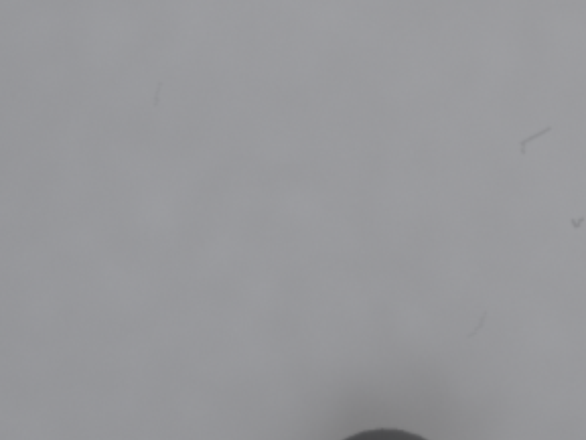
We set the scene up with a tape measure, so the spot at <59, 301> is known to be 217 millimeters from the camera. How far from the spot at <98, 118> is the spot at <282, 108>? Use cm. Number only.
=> 3.9
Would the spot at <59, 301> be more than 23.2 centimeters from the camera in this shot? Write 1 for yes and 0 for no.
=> 0
